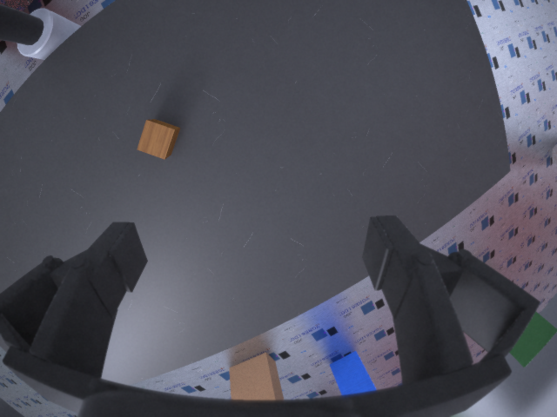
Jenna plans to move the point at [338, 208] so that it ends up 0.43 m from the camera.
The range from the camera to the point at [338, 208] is 0.479 m.
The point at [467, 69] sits 0.426 m from the camera.
